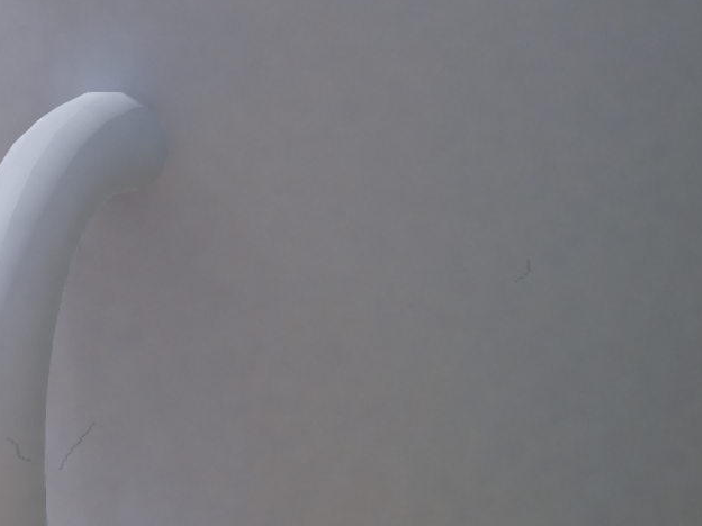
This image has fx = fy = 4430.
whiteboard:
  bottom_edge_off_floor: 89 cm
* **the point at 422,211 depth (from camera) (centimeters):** 42.4
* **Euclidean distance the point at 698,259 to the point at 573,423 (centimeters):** 2.2
